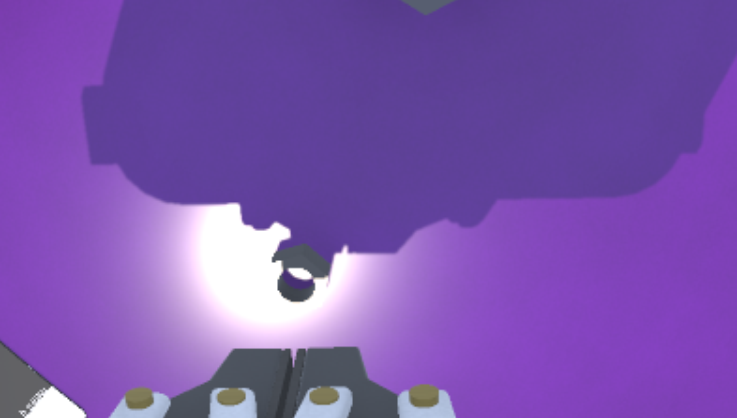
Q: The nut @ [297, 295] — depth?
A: 16.4 centimeters.
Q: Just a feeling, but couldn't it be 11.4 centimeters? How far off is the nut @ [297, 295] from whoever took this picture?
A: 16.4 centimeters.
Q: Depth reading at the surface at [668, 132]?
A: 15.2 centimeters.
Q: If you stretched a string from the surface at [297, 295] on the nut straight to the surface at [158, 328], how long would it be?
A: 3.7 centimeters.
